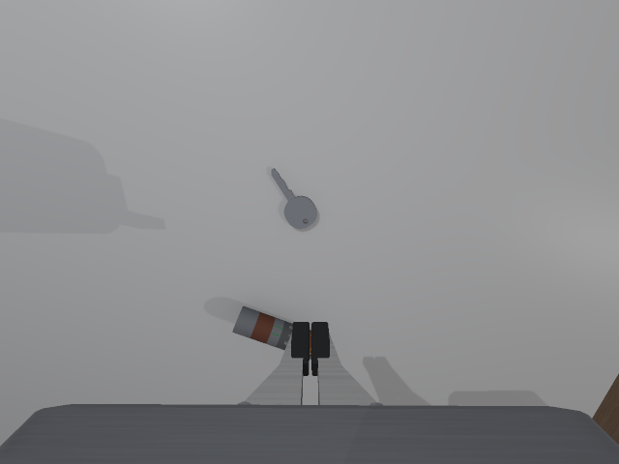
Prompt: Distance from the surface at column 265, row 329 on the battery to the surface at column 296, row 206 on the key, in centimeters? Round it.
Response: 10 centimetres

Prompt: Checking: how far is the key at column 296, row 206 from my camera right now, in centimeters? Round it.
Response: 19 centimetres

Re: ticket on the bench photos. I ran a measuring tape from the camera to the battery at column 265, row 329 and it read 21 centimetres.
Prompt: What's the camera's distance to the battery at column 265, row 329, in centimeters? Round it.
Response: 21 centimetres

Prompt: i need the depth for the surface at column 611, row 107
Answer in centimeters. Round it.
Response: 17 centimetres

